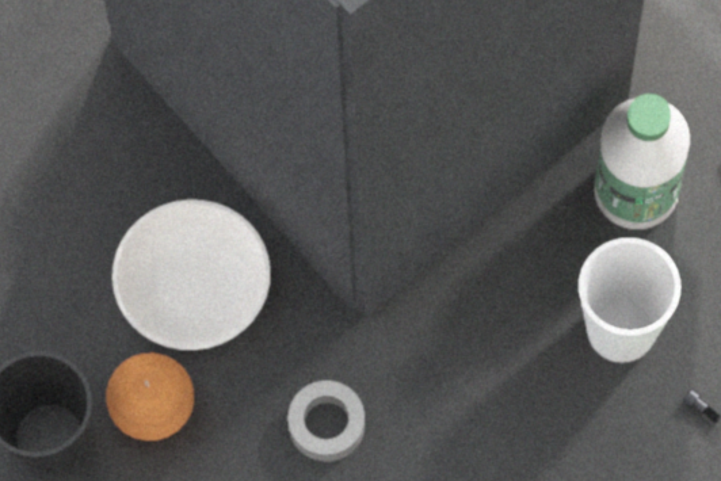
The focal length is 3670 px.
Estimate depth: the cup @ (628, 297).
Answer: 261 centimetres
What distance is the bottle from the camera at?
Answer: 252 centimetres
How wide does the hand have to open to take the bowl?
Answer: 11 centimetres
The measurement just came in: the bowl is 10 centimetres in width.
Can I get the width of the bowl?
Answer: 10 centimetres
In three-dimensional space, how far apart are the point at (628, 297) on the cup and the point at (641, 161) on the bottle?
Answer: 12 centimetres
